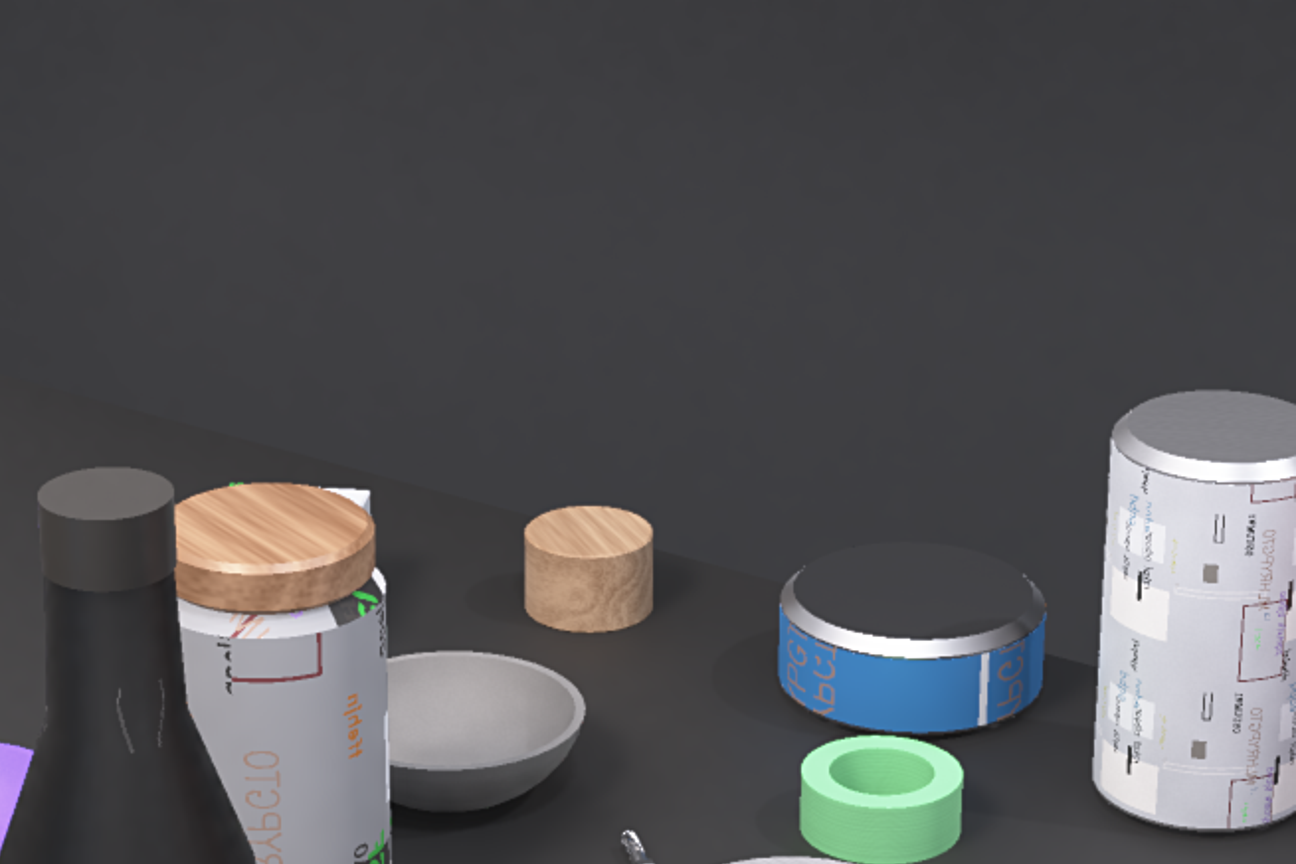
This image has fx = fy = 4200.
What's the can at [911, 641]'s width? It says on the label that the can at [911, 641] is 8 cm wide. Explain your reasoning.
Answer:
True size = 8.0 cm, as given
So the width is 8.0 cm.
